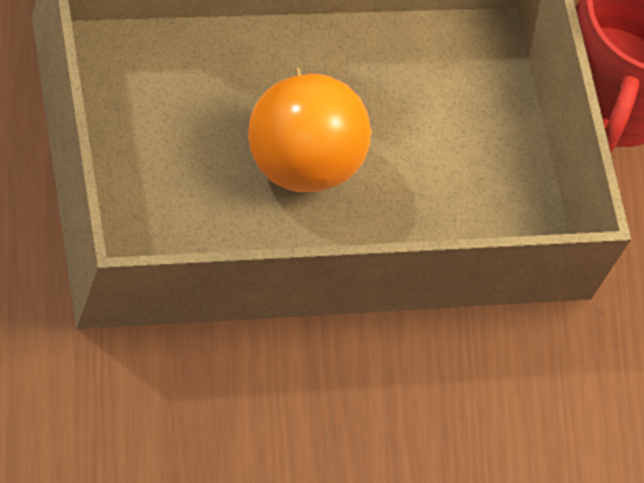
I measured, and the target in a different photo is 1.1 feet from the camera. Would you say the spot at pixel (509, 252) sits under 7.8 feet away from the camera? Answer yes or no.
Yes.
